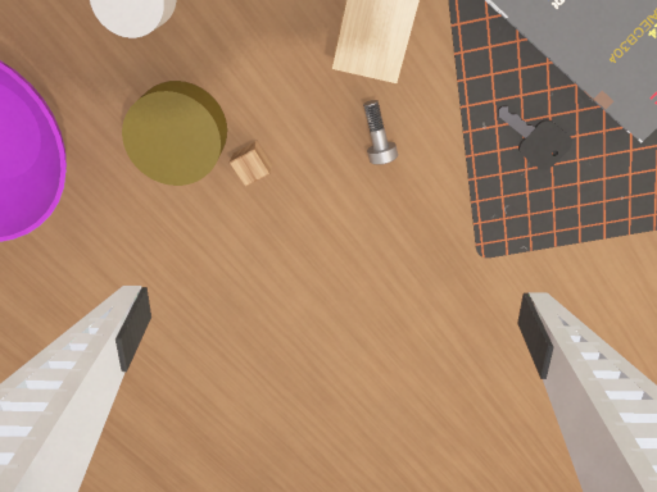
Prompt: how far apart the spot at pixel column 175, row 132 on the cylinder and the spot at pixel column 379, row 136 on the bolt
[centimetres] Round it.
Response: 13

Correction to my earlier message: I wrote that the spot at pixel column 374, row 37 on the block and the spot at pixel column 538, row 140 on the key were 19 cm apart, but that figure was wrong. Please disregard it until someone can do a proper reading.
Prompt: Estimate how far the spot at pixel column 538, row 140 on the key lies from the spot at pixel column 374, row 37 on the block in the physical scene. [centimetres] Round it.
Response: 13

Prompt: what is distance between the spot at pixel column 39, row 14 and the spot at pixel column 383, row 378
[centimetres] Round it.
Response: 35

